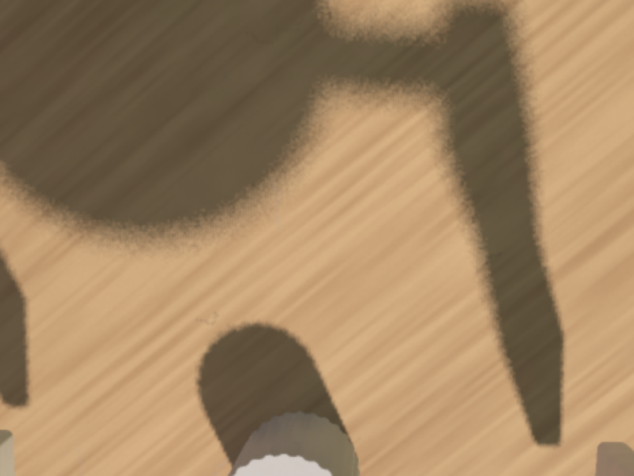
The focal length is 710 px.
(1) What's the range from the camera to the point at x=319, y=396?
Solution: around 0.15 metres
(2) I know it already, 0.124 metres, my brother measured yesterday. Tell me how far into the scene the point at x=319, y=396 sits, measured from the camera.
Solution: 0.124 metres
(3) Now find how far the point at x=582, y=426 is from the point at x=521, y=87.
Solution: around 0.059 metres
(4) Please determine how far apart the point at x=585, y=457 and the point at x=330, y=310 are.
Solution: around 0.051 metres
